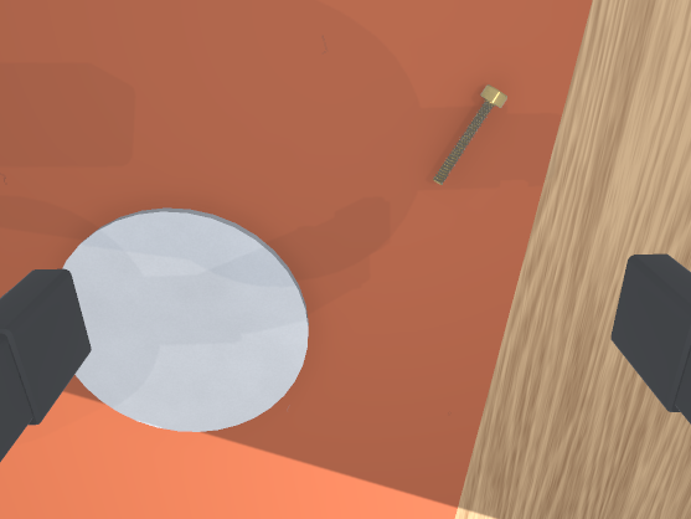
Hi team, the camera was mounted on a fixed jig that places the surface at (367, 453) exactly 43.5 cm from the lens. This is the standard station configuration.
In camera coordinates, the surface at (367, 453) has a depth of 43.5 cm.
